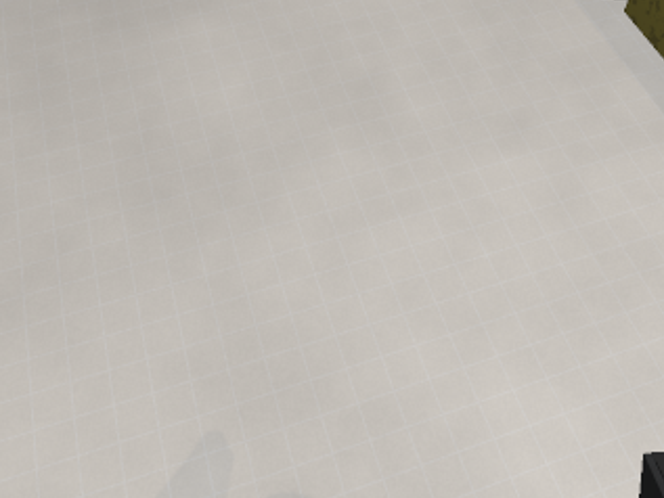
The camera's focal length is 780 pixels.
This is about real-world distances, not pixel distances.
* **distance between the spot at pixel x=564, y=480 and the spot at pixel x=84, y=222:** 0.15m.
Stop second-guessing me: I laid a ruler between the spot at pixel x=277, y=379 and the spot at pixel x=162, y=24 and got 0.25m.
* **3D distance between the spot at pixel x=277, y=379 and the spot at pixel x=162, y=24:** 0.25m.
